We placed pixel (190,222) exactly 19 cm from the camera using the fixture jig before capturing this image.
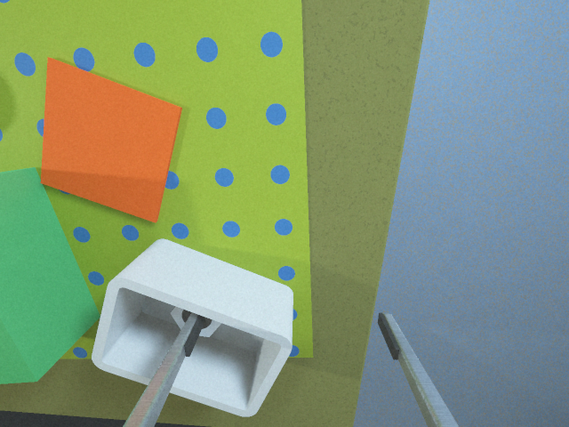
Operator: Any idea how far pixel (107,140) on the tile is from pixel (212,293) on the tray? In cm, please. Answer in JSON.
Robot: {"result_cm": 11.4}
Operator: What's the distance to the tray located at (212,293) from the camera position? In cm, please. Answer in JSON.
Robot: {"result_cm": 16.5}
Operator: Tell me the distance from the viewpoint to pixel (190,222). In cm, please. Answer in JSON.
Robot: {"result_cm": 19}
